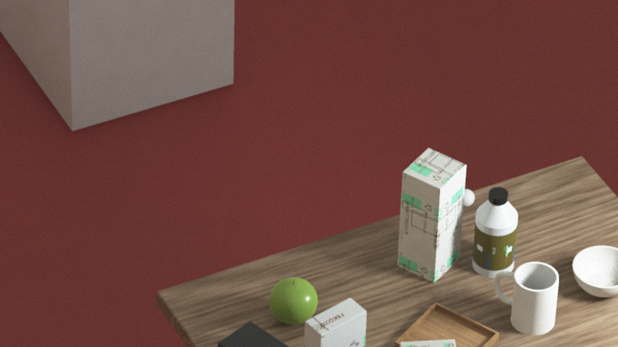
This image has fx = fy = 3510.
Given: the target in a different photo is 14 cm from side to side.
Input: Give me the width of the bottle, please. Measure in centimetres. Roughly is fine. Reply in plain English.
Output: Measured across, the bottle comes to 6 cm.
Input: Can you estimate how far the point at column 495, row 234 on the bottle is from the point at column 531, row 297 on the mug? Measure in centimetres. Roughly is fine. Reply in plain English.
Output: In the real scene, the point at column 531, row 297 on the mug and the point at column 495, row 234 on the bottle are separated by 14 cm, point to point.
